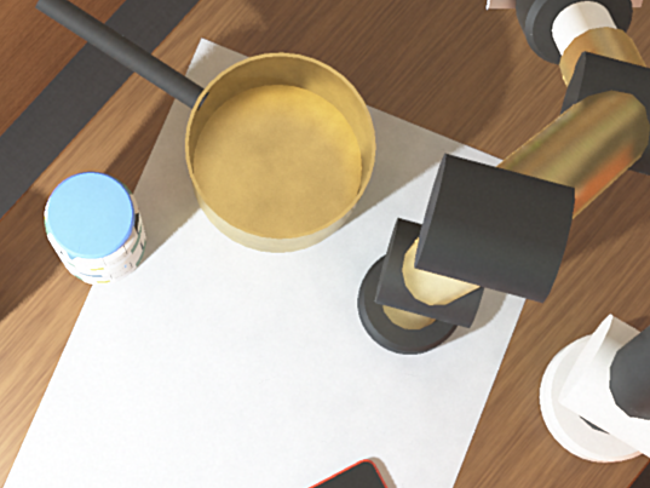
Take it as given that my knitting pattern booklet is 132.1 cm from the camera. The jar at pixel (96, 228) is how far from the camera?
144.6 cm or so.

